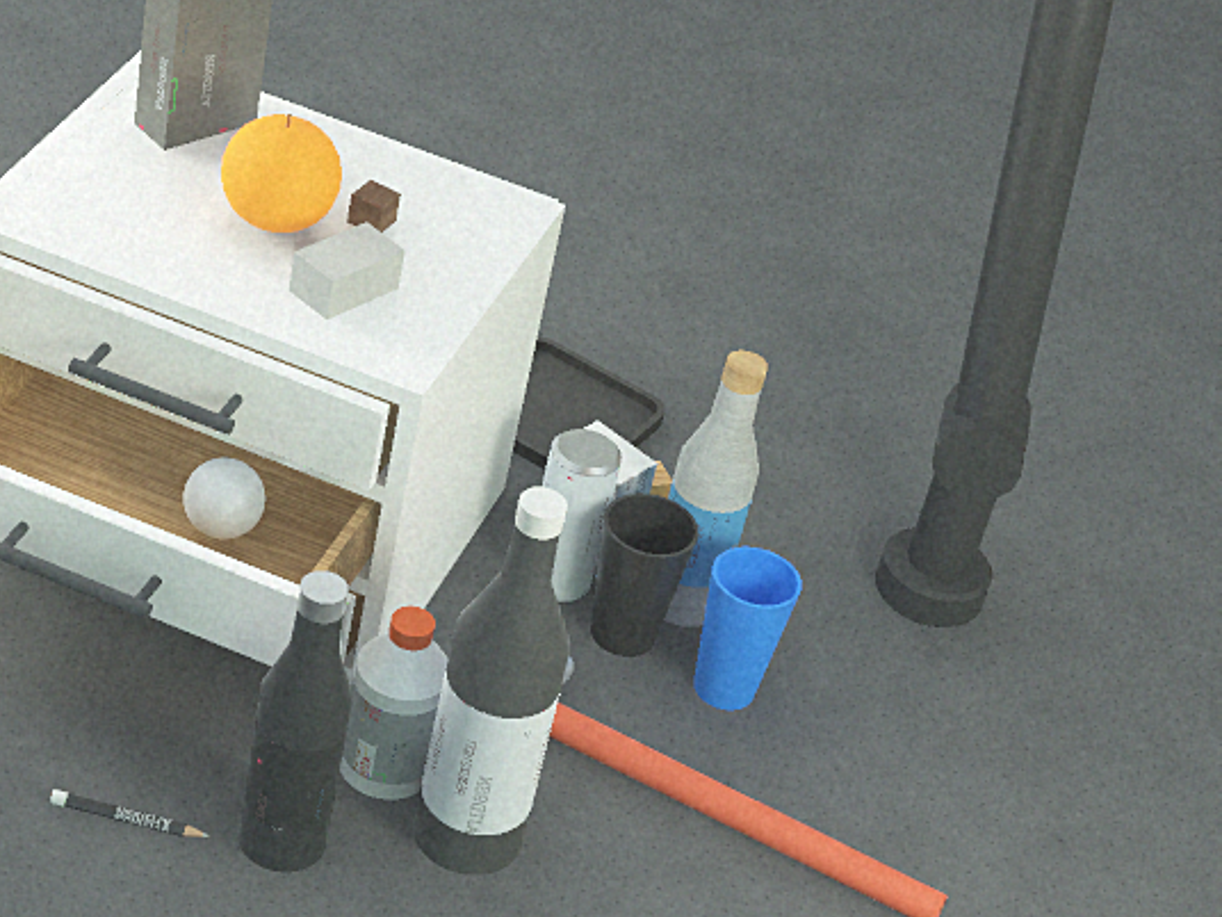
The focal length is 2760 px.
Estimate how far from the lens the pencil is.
roughly 1.85m

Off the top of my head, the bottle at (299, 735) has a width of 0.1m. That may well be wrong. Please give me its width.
roughly 0.06m

